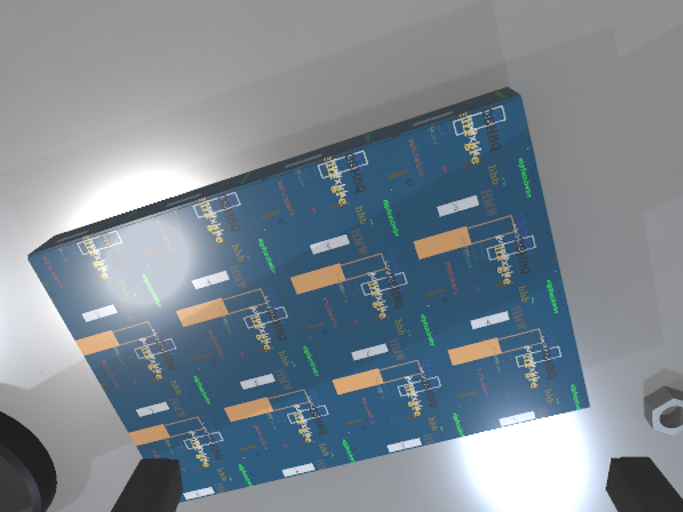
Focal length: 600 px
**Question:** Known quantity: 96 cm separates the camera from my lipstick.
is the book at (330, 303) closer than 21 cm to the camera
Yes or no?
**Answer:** No

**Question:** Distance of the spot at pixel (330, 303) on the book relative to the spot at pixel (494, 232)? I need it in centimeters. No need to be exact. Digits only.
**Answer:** 7

